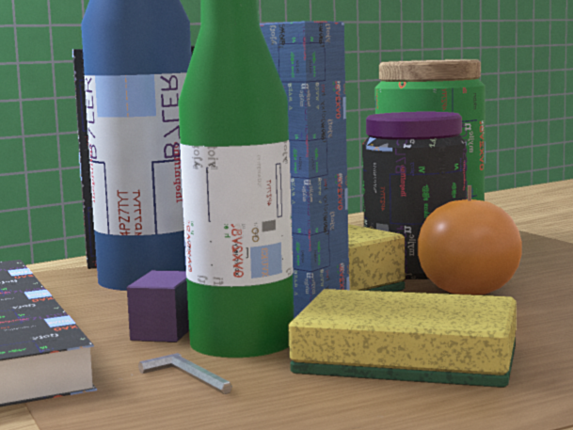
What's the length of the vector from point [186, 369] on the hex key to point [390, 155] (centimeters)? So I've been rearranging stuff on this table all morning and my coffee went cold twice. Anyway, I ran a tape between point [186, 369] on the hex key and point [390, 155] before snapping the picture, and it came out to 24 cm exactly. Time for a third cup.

24 cm

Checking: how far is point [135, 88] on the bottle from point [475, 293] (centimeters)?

26 cm

